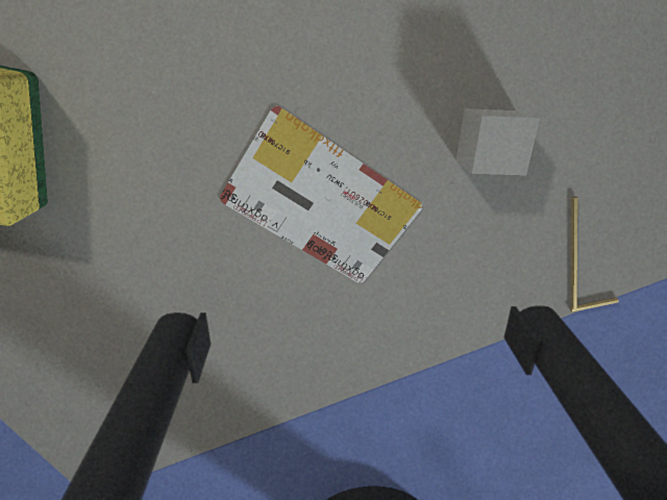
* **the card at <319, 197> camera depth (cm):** 20.8
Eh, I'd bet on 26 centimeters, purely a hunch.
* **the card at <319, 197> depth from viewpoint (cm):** 20.8
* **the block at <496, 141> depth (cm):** 17.6
